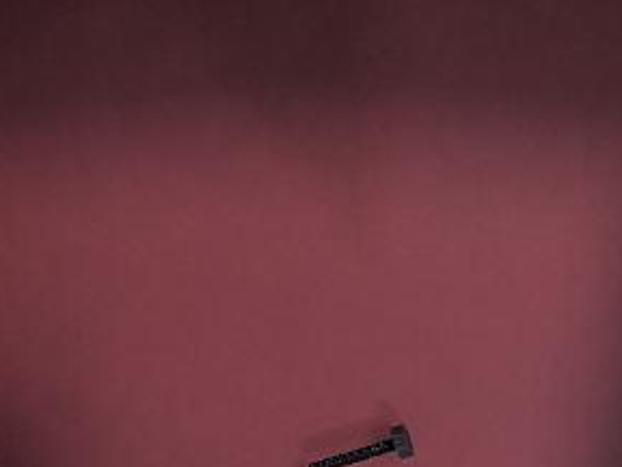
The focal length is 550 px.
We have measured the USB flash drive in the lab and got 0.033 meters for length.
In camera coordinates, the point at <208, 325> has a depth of 0.147 meters.
